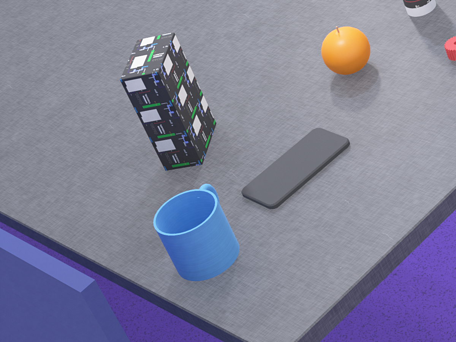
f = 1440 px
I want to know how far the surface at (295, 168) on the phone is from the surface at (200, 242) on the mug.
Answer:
Estimated: 21 cm.
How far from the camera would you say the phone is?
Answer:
Its depth is about 194 cm.
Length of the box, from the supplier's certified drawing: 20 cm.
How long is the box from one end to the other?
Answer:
I'll go with the given 20 cm.
